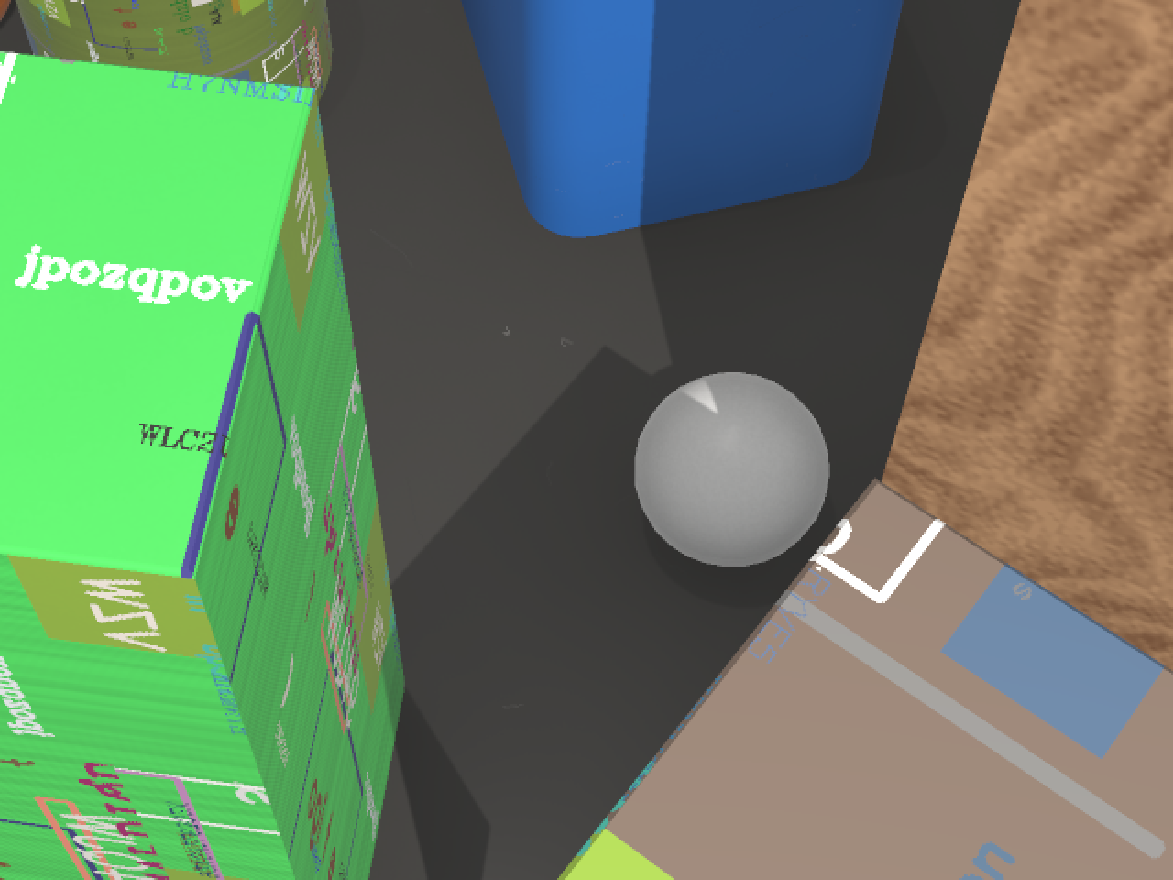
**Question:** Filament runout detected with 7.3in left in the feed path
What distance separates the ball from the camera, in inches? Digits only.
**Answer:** 16.8

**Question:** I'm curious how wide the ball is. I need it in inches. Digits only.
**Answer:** 1.5

